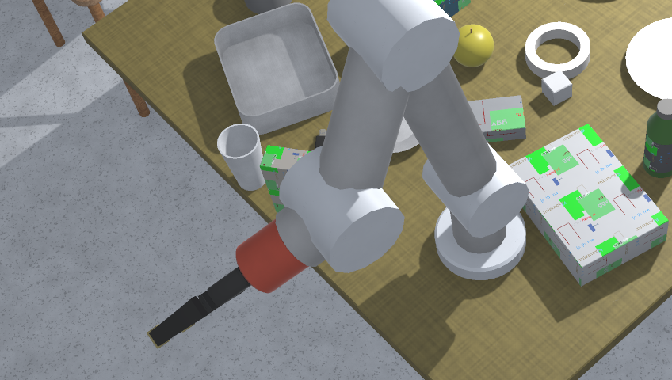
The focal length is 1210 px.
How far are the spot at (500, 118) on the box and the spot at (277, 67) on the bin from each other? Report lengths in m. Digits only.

0.42

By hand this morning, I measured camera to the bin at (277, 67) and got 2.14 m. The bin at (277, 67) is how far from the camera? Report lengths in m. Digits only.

2.14

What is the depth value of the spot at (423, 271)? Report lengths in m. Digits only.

1.87

